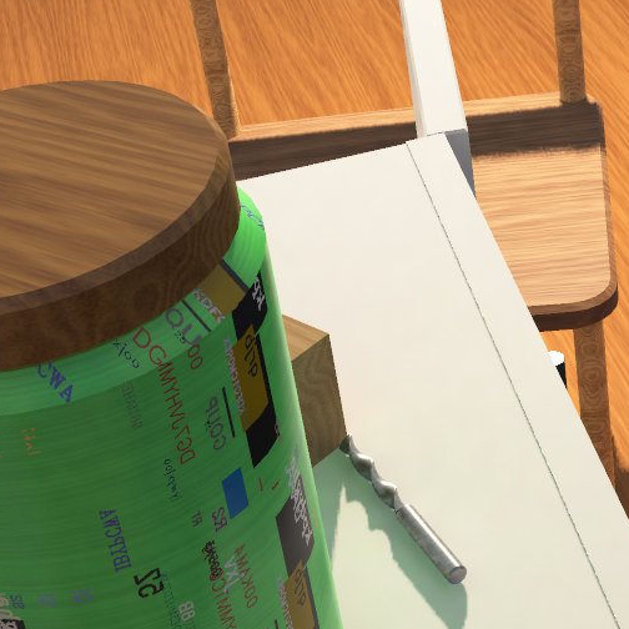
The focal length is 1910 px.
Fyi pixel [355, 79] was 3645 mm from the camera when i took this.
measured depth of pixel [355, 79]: 3645 mm
